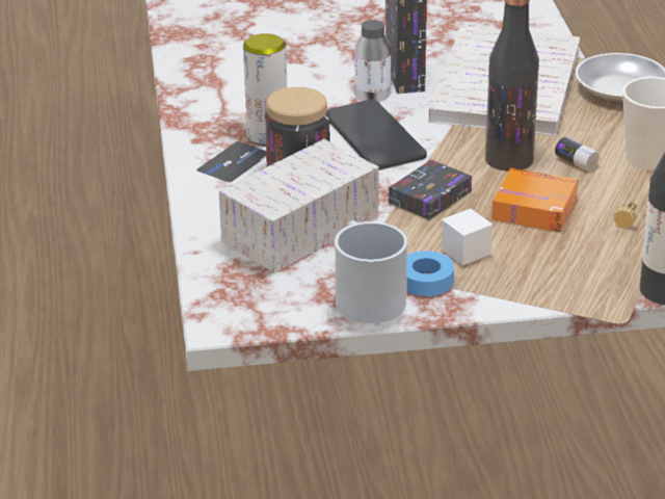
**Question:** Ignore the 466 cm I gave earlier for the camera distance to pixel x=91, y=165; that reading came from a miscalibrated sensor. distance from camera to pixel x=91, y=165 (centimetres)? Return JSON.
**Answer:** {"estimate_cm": 364}

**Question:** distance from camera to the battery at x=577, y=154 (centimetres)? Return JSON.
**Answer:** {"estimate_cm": 216}

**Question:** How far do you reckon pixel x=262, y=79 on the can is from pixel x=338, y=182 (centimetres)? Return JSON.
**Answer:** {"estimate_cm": 22}

